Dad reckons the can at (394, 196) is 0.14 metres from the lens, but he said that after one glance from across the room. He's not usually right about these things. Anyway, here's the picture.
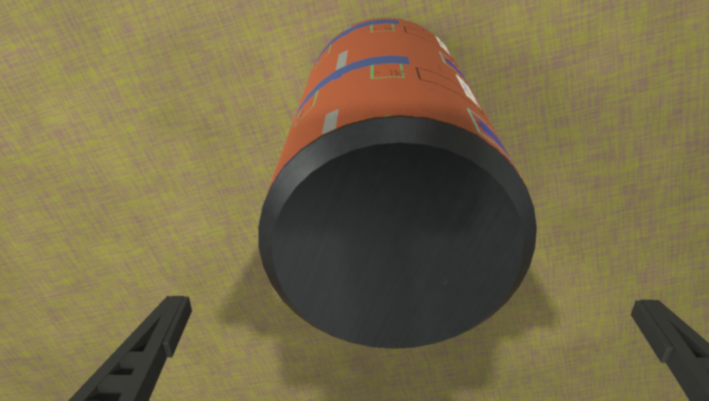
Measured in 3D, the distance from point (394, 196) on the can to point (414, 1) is 0.125 metres.
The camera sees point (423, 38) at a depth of 0.184 metres.
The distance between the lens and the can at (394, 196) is 0.111 metres.
